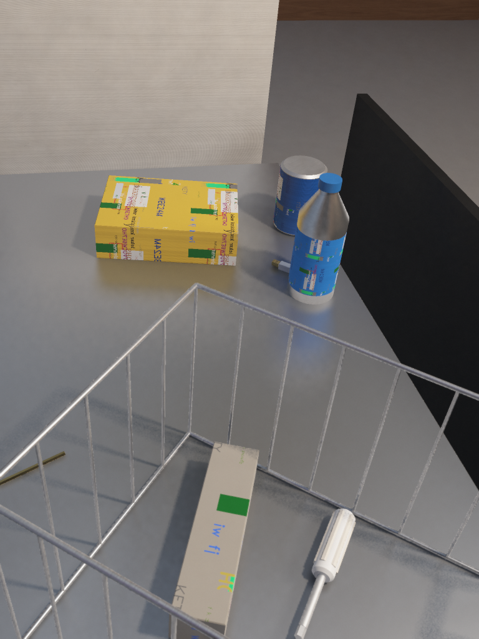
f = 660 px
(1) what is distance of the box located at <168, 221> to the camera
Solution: 976 mm
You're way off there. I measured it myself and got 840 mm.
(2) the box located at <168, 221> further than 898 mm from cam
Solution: Nope
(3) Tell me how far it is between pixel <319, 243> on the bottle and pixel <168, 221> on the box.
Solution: 203 mm
